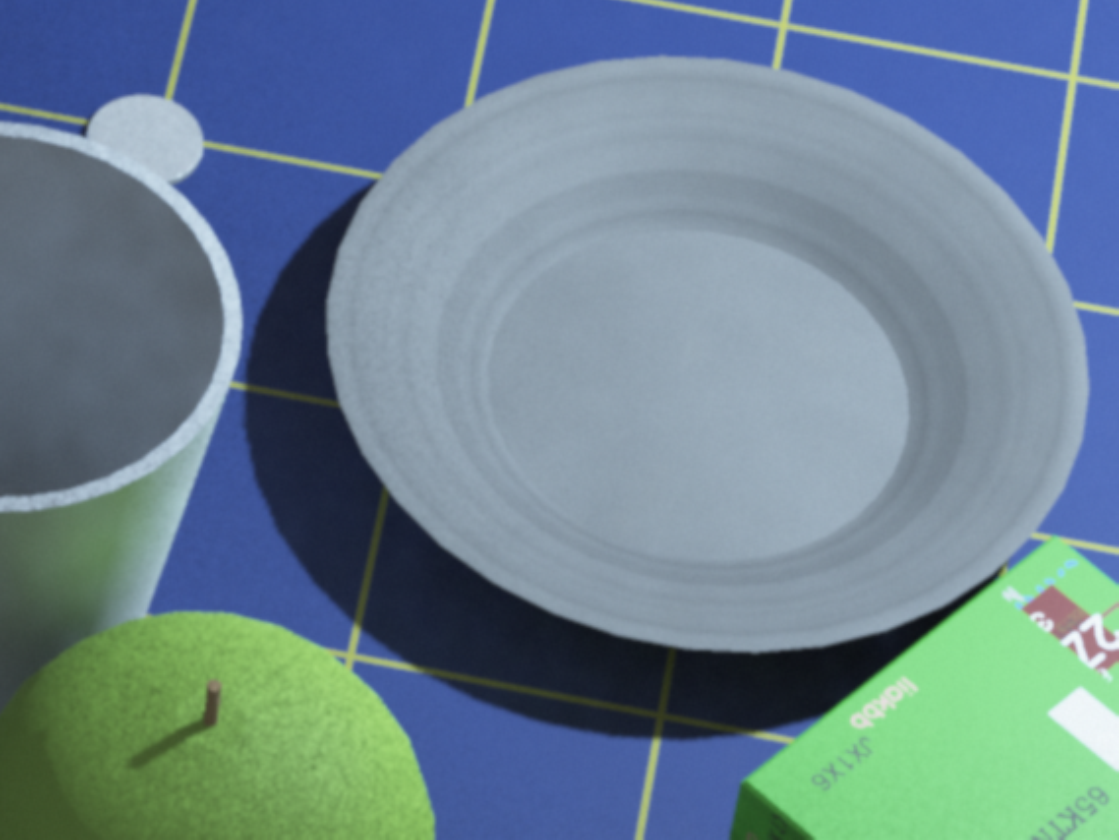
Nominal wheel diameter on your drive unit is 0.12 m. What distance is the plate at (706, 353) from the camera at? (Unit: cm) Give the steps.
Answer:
Real size ≈ 14.1 cm
Edges: (330, 285), (1083, 422)
Apparent size = √((1083 - 330)² + (422 - 285)²) = 765 px
Focal length ≈ 7390 px
Distance from the camera = focal length × real size / apparent size = 7390 × 14.1 / 765 = 136.2 cm
